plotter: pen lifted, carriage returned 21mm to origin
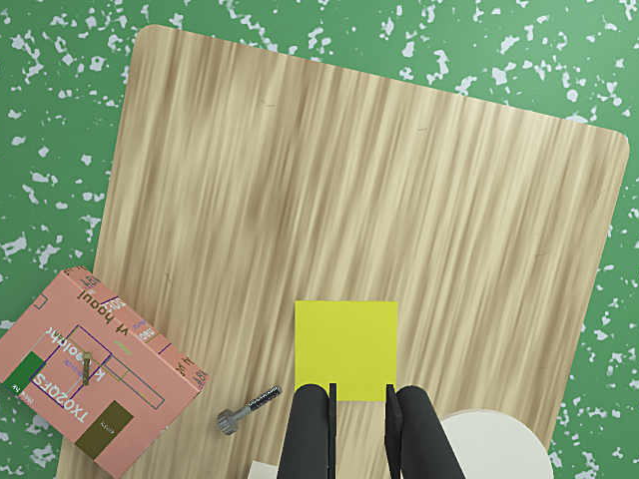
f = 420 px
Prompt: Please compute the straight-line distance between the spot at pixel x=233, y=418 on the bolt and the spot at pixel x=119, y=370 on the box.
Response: Straight line: 71mm.

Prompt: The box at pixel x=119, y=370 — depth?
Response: Maybe 243mm.

